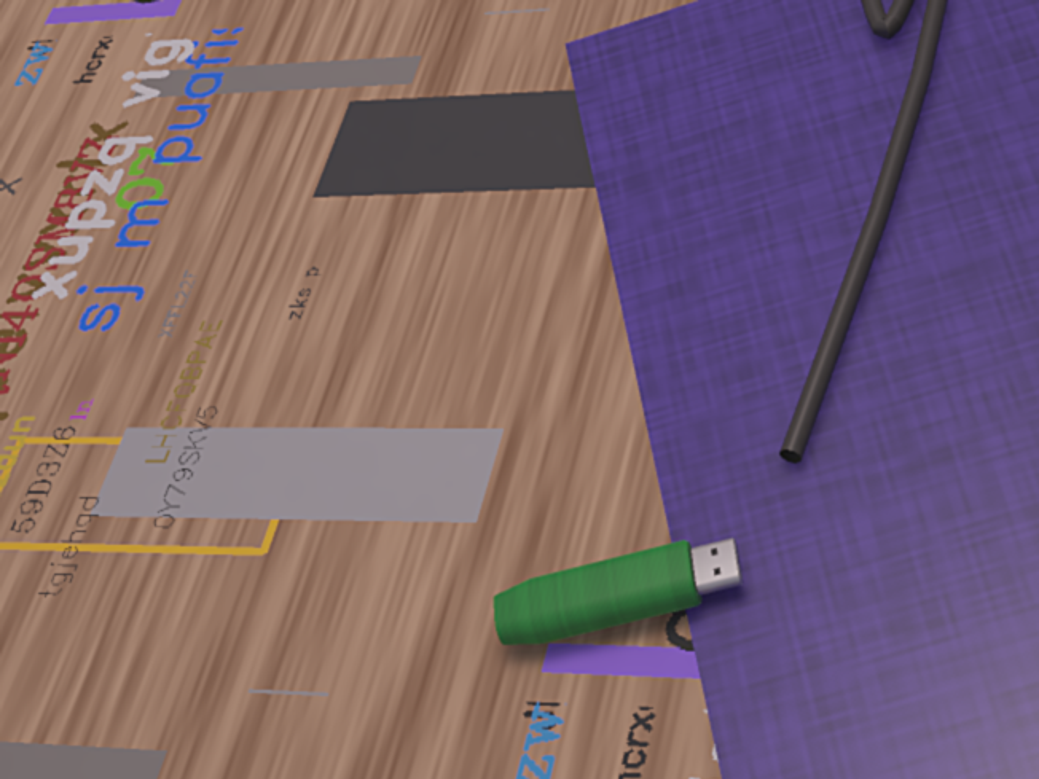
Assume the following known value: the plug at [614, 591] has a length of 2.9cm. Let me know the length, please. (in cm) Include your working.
Physical size = 2.9 cm (from the question)
So the length is 2.9 cm.
